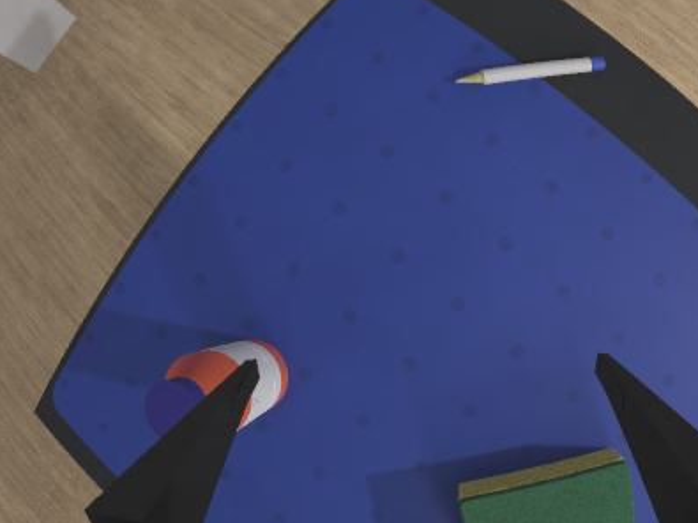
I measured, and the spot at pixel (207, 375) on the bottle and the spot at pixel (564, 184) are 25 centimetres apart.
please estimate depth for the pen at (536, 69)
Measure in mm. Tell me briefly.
314 mm.

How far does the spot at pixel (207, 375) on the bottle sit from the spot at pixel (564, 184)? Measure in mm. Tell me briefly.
Straight line: 250 mm.

